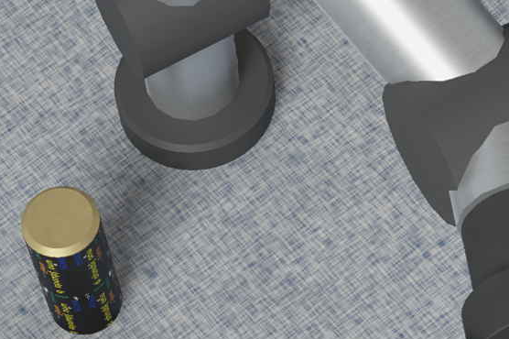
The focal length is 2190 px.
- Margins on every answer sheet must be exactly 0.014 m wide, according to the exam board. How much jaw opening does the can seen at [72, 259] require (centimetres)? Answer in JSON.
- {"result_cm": 5}
